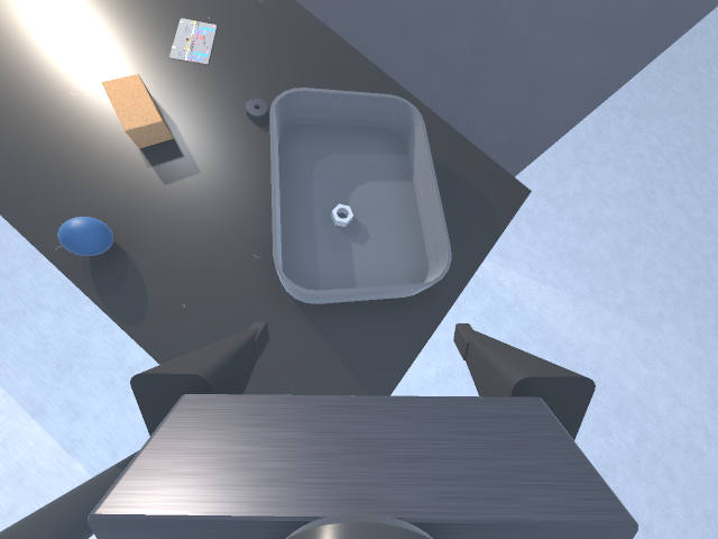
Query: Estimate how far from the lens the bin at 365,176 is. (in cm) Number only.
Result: 40.6
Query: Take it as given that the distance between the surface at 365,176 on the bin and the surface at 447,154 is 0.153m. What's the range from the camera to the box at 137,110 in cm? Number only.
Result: 34
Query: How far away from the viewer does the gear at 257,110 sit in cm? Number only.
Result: 39.4
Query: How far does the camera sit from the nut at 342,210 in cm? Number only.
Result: 37.5
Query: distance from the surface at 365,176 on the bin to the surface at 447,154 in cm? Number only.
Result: 15.3
